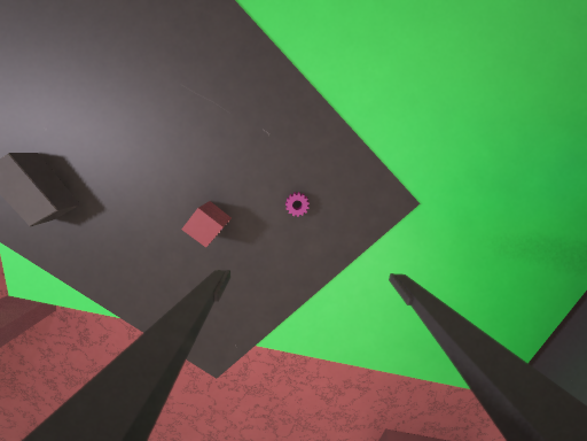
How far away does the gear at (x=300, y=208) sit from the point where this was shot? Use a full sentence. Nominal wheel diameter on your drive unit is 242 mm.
The gear at (x=300, y=208) has a depth from the camera of 233 mm.
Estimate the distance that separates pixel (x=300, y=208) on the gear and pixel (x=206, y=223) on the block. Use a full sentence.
The vector from pixel (x=300, y=208) on the gear to pixel (x=206, y=223) on the block has a length of 98 mm.
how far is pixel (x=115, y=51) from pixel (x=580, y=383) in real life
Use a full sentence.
Going straight from pixel (x=580, y=383) to pixel (x=115, y=51) covers 663 mm.
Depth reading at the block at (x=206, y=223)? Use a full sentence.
The block at (x=206, y=223) sits 217 mm from the camera.
